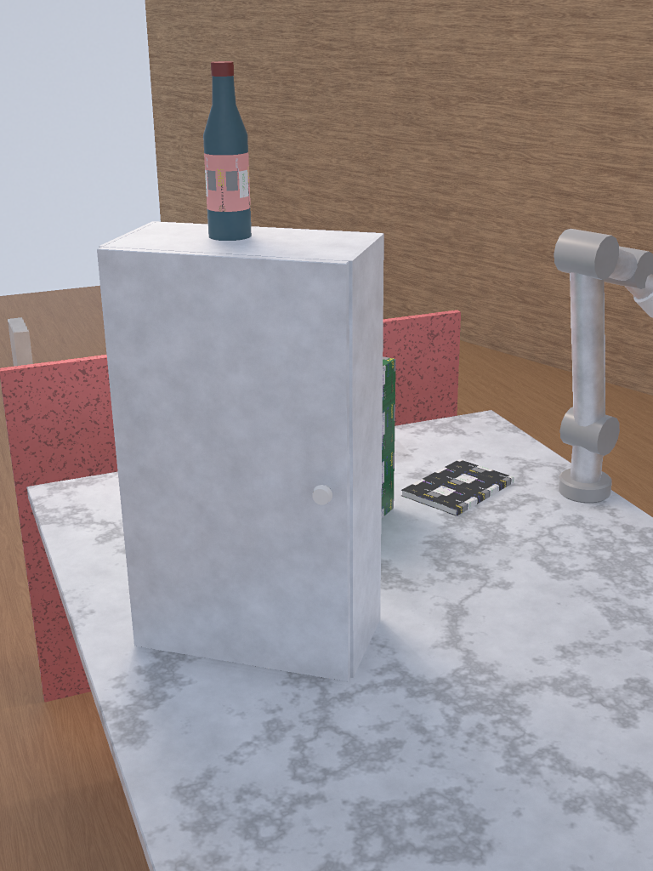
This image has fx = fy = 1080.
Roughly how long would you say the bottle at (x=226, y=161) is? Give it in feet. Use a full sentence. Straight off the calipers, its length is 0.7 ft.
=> The overall length of the bottle at (x=226, y=161) works out to 0.7 ft.
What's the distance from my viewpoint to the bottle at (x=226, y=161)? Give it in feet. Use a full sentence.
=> The camera sees the bottle at (x=226, y=161) at a depth of 4.3 ft.
